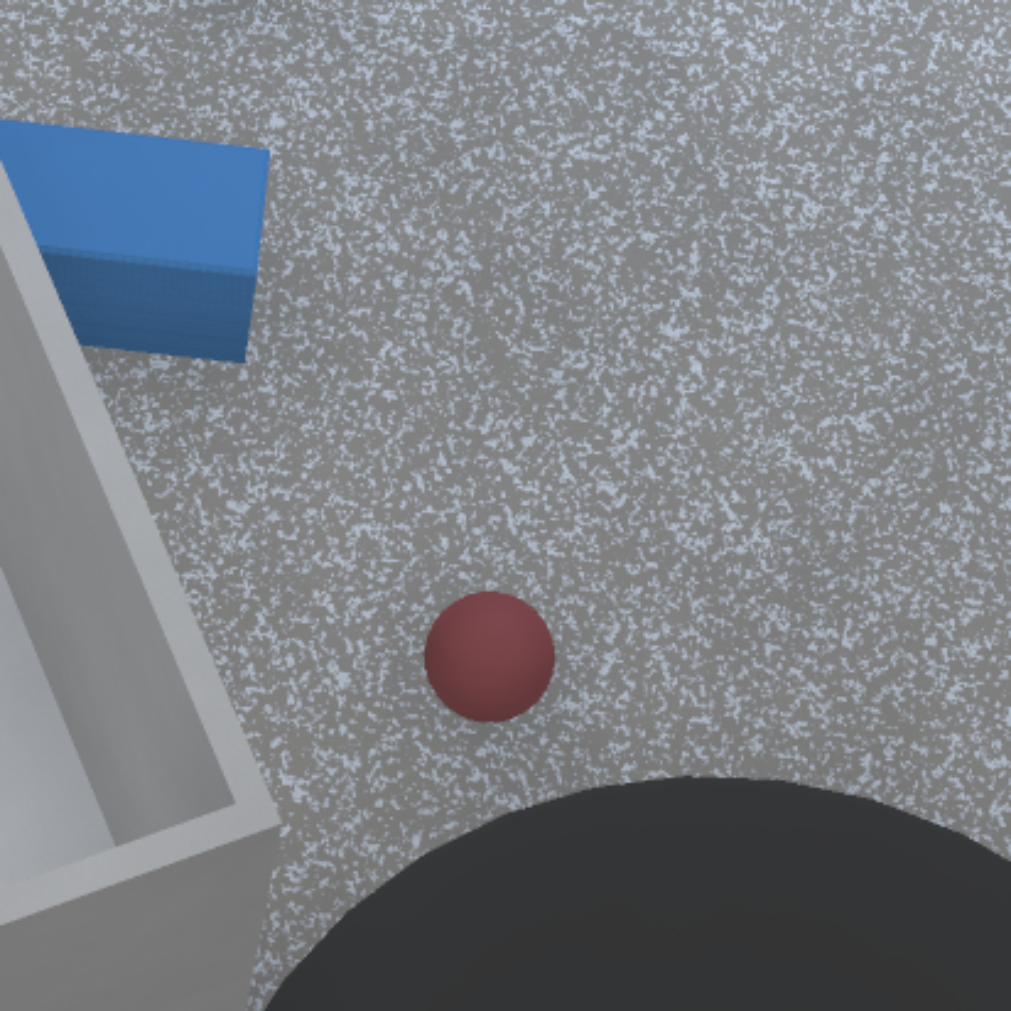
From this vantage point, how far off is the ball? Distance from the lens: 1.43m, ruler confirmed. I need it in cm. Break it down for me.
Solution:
Distance from the camera ≈ 143.0 cm (as stated)
No estimate is needed, so the answer is 143.0 cm.
